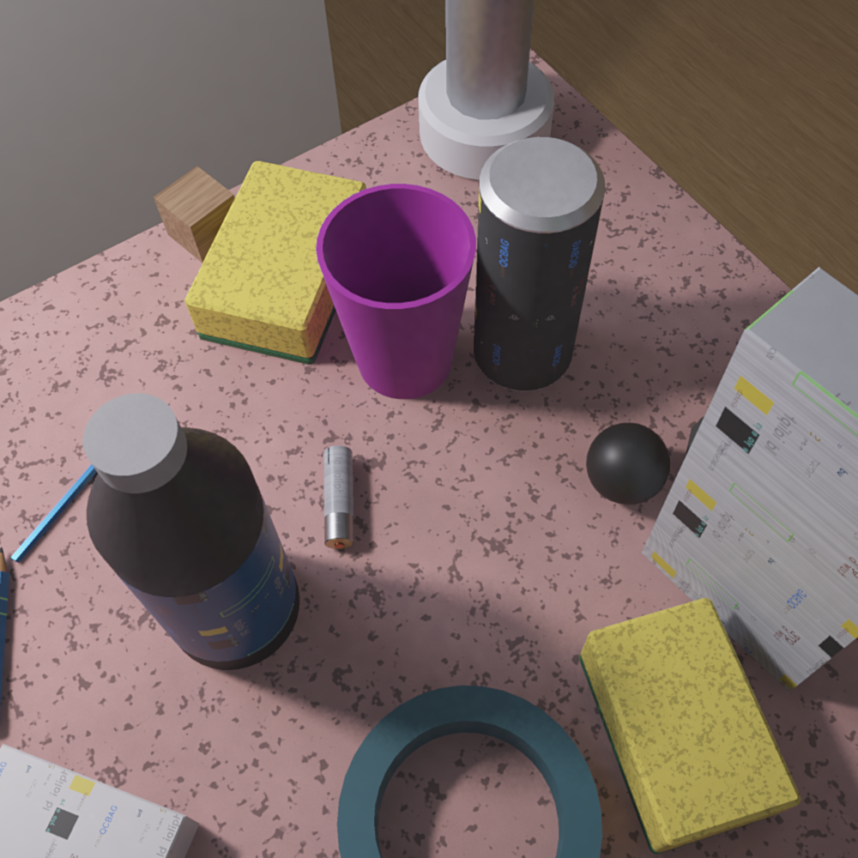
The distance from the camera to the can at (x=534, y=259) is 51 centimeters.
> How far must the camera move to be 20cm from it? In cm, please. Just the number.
31
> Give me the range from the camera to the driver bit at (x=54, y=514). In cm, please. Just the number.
59.1
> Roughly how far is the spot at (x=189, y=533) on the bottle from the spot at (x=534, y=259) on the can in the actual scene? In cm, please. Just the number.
23
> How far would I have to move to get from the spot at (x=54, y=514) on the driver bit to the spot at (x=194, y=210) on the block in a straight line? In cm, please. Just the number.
22.6
